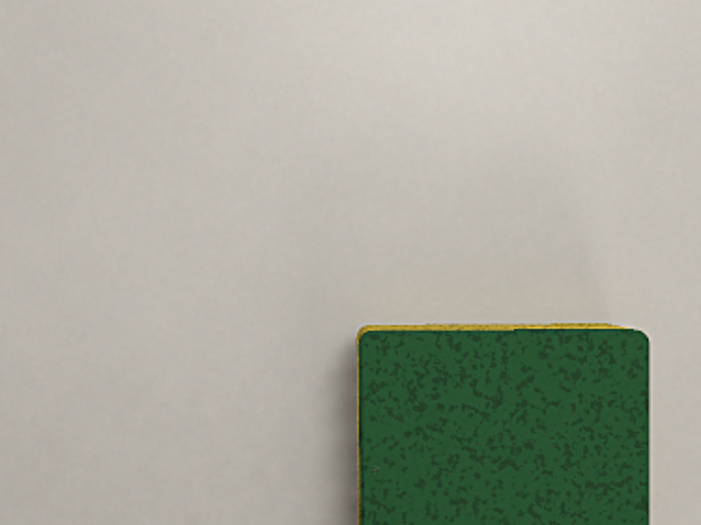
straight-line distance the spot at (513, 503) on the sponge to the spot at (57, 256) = 14.5 cm
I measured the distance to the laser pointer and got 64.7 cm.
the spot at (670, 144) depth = 22.9 cm
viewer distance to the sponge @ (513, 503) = 20.3 cm
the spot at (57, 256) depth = 22.5 cm
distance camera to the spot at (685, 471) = 22.9 cm
